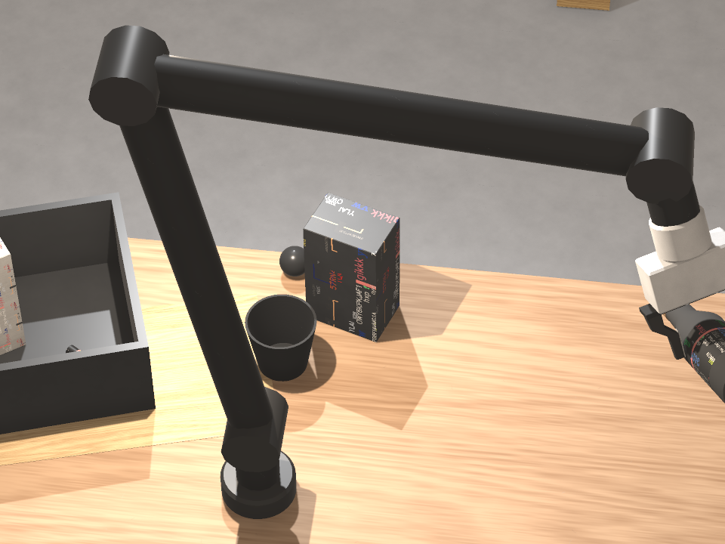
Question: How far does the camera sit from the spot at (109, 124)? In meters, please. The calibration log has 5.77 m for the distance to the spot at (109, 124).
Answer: 5.77 m

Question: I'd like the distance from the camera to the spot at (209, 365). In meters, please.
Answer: 3.51 m

